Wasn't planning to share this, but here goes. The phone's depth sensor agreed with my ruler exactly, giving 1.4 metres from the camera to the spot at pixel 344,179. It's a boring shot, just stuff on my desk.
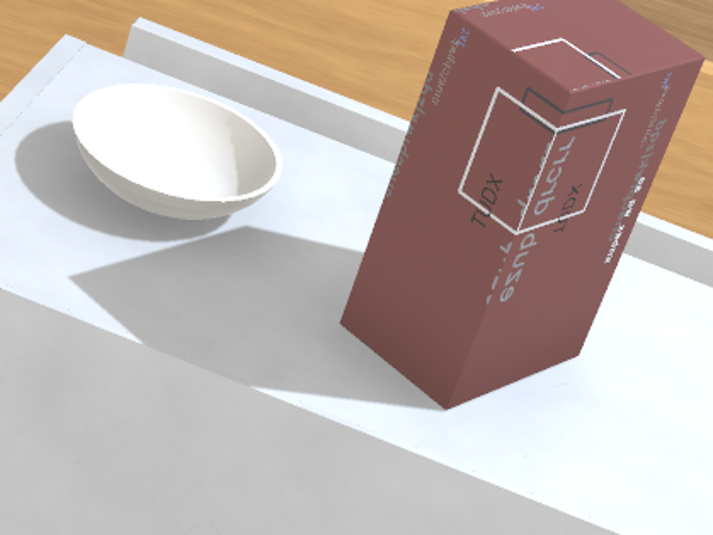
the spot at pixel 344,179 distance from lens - 1.4 metres
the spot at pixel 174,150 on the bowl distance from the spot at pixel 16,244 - 0.159 metres
